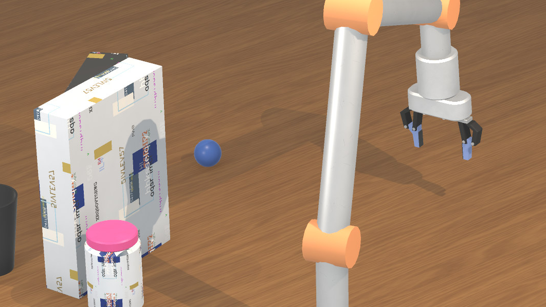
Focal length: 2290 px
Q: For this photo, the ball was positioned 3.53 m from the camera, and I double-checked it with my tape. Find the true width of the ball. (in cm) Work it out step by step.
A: Depth = 353.0 cm (as stated)
Opposite edges: (194, 153), (221, 153)
Span in the image = 221 - 194 = 27 px
Real span = depth * span in the image / focal length = 353.0 * 27 / 2290 = 4.2 cm
